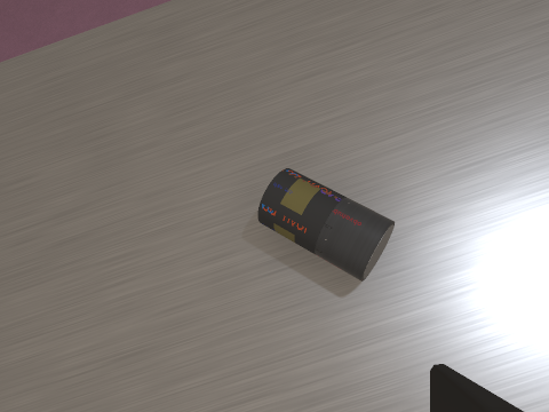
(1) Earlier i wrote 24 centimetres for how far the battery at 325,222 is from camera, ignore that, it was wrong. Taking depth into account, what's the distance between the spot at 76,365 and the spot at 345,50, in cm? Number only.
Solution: 24.5
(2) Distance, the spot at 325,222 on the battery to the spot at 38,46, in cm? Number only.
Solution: 185.1
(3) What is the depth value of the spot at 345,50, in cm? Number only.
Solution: 28.8
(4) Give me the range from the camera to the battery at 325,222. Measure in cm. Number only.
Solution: 20.9
